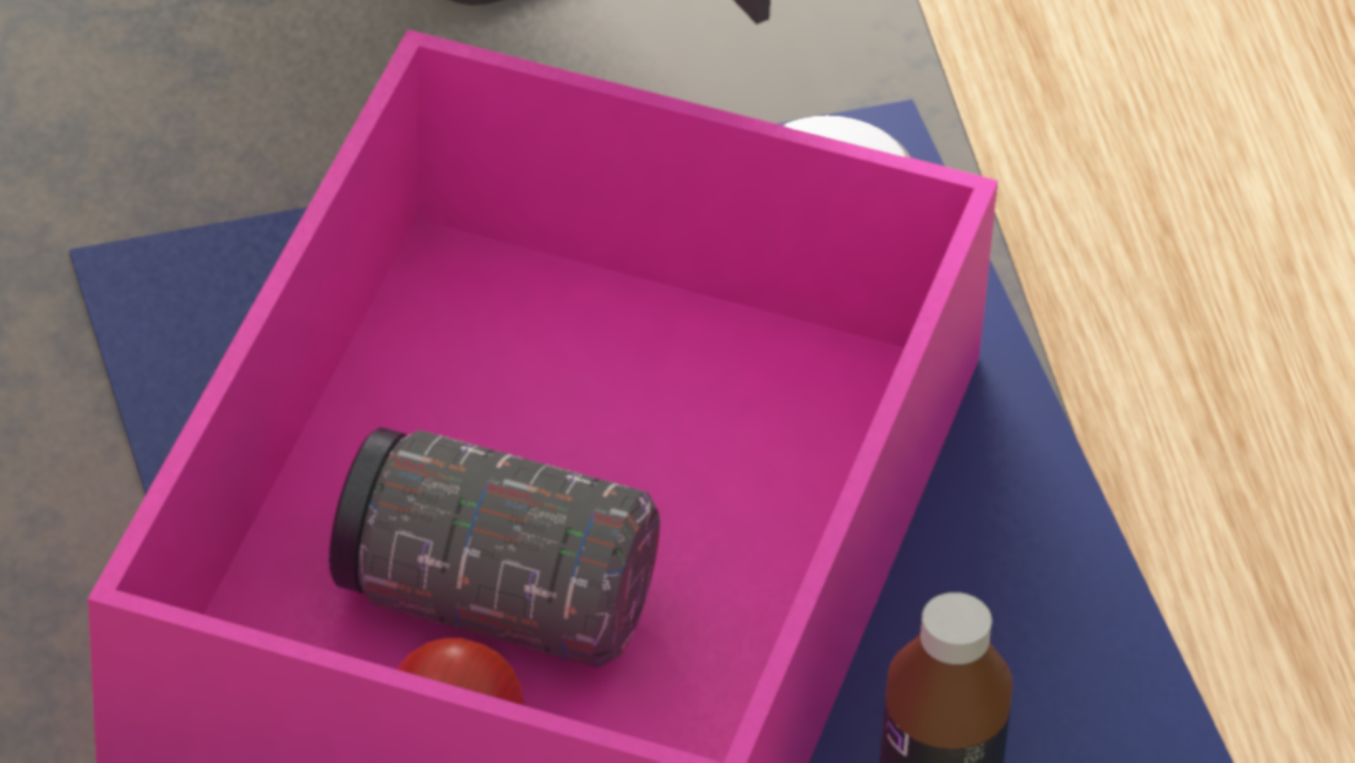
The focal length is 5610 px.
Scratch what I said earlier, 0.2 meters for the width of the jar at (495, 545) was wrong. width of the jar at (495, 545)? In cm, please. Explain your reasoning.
Depth ≈ 257.3 cm
Opposite edges: (469, 632), (517, 457)
Size in pixels = √((517 - 469)² + (632 - 457)²) = 181 px
Physical size = depth · size in pixels / focal length = 257.3 · 181 / 5610 = 8.3 cm
